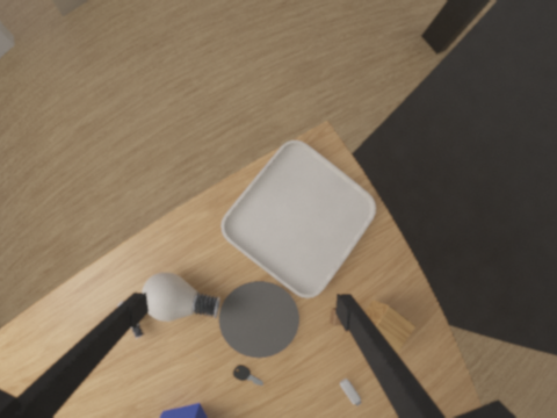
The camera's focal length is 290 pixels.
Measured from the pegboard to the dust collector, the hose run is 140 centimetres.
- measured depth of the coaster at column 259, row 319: 31.7 centimetres
